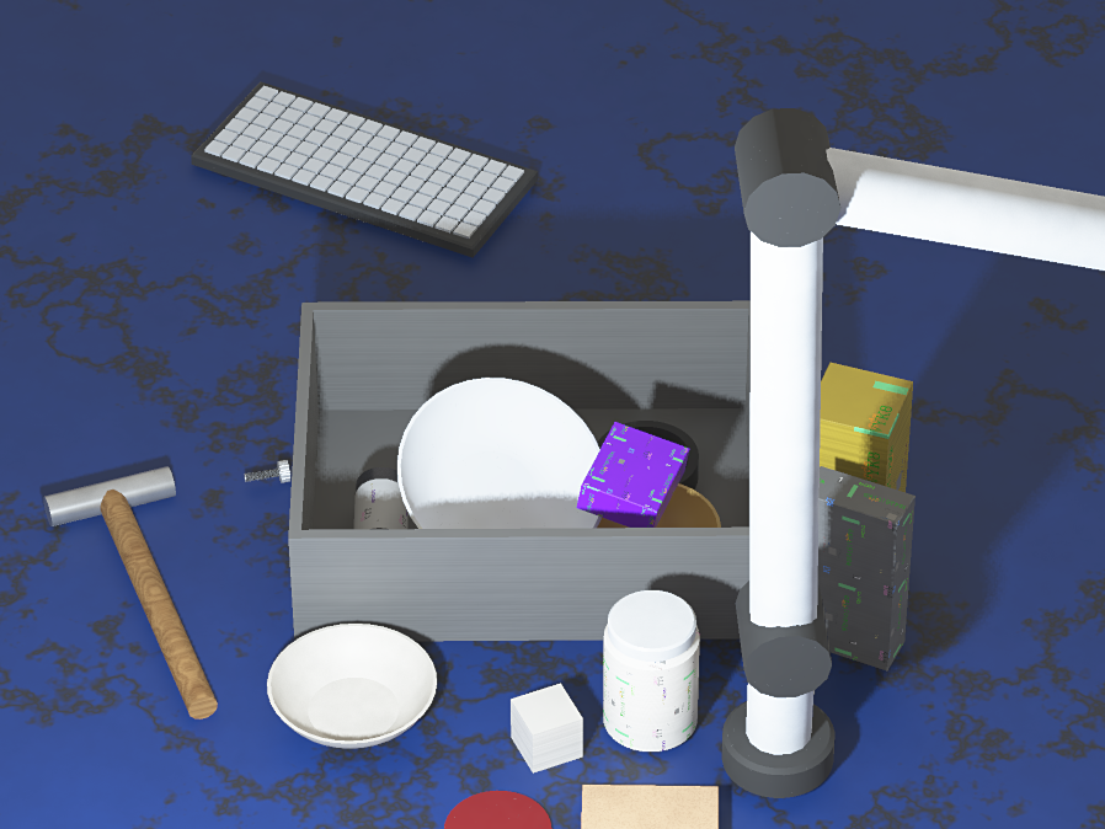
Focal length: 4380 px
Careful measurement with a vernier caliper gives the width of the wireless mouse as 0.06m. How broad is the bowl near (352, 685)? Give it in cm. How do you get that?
Distance ≈ 360.7 cm
Endpoints: (267, 686), (436, 686)
Size in pixels = 436 − 267 = 169 px
Actual size = distance × size in pixels ÷ focal length = 360.7 × 169 ÷ 4380 = 13.9 cm
